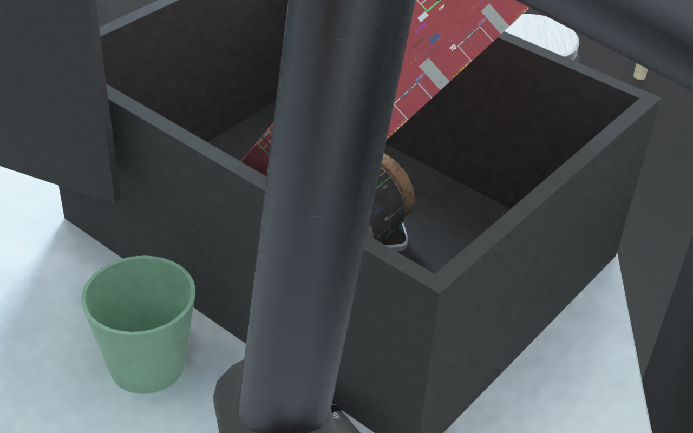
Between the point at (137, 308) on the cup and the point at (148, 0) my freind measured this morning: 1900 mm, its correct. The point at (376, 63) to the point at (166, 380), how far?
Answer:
478 mm
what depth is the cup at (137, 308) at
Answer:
The depth is 809 mm.
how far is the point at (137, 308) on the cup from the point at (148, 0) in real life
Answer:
It's 1900 mm, as stated.
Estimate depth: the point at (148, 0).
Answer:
2576 mm from the camera.
